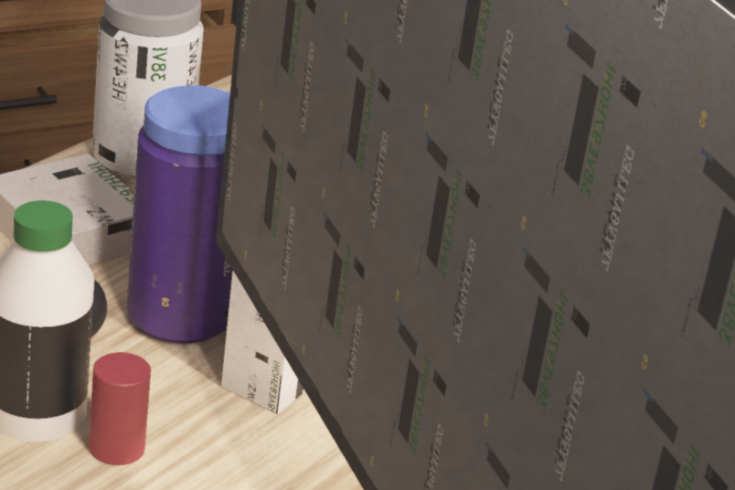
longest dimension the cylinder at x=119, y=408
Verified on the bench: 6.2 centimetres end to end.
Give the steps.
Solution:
Actual span: about 6.2 cm, as given
Answer: 6.2 cm
